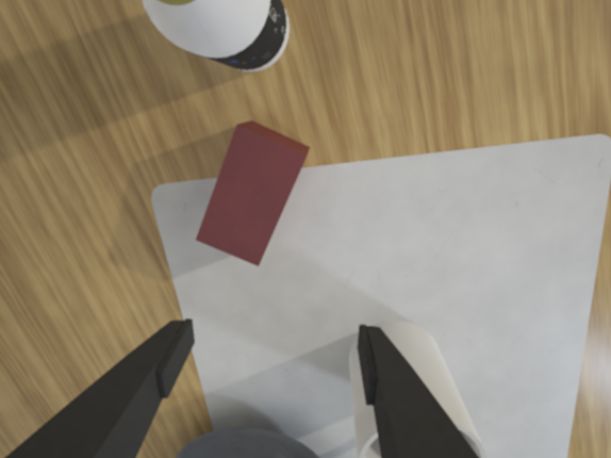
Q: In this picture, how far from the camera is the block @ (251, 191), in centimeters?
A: 23.6 centimeters
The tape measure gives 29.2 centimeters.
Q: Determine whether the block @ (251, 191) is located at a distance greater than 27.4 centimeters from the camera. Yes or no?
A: yes
